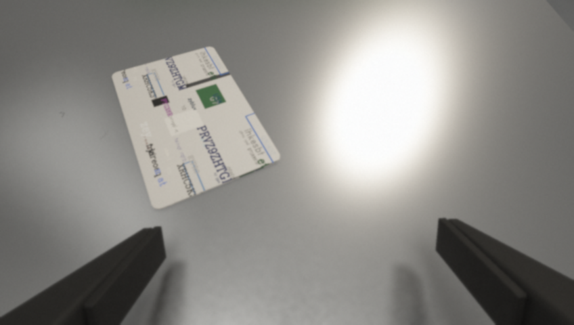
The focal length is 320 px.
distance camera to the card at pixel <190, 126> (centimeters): 14.4
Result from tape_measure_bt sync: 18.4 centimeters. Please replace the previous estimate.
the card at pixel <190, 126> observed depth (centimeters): 18.4
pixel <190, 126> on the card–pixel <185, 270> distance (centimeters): 8.2
